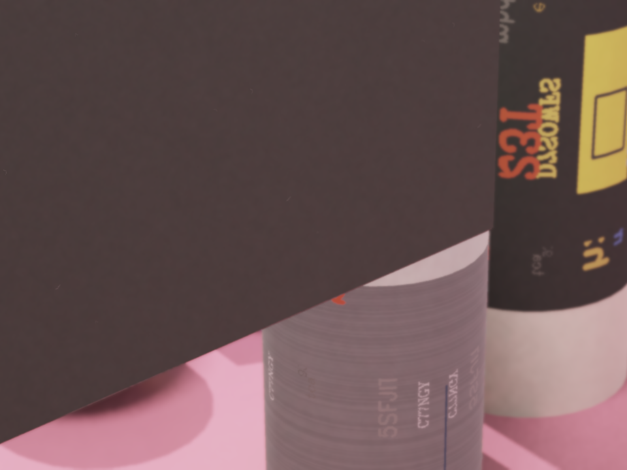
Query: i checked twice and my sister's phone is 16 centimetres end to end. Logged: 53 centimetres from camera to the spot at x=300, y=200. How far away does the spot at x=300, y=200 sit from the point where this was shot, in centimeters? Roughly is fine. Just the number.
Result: 53
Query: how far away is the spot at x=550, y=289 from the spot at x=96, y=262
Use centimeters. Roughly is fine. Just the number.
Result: 39
